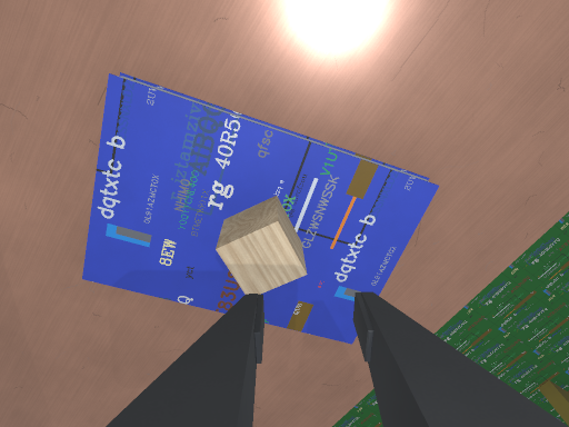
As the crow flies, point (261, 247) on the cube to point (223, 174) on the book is 0.056 meters.
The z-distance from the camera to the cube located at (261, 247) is 0.196 meters.
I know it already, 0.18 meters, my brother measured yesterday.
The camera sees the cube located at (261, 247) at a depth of 0.18 meters.
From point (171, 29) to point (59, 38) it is 0.06 meters.
